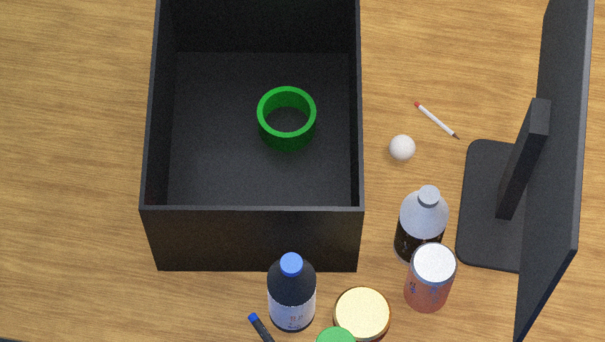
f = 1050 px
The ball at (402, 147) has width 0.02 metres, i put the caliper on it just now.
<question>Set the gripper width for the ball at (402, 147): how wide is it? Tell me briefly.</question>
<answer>0.02 metres</answer>
